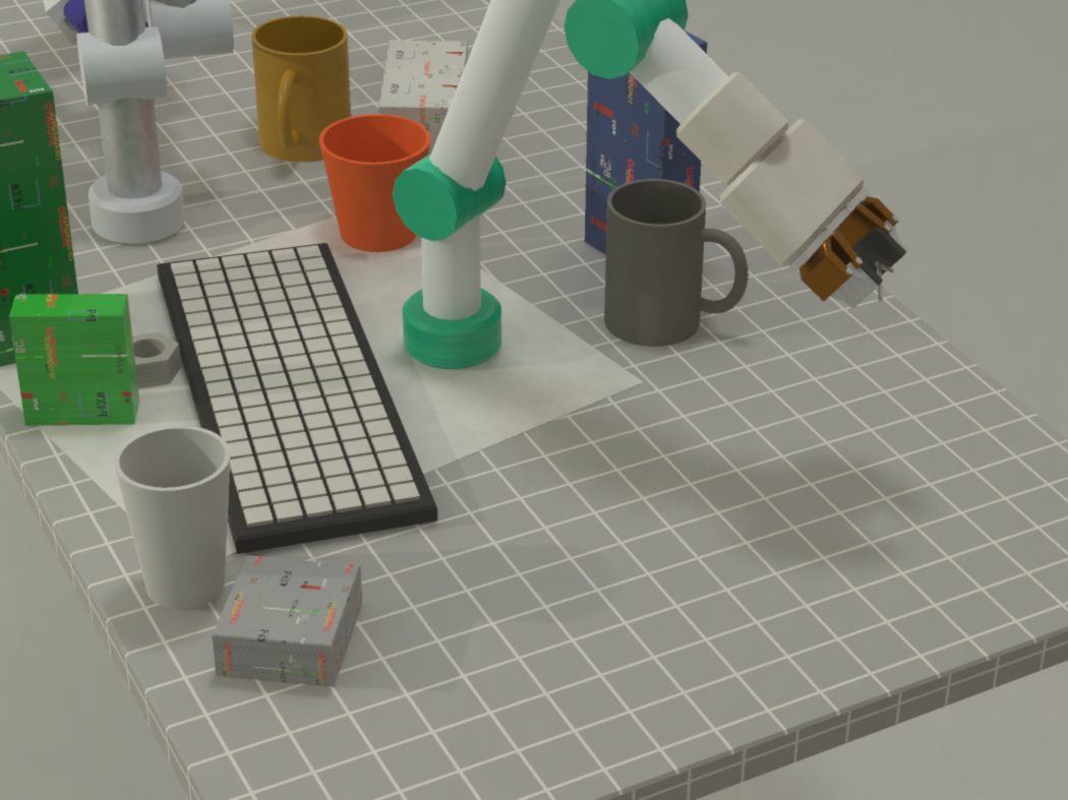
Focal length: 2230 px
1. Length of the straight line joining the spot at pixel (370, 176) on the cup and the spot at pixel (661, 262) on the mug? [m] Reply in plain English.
They're about 0.25 m apart.
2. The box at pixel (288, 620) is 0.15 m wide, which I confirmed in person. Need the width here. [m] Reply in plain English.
I'll go with the given 0.15 m.
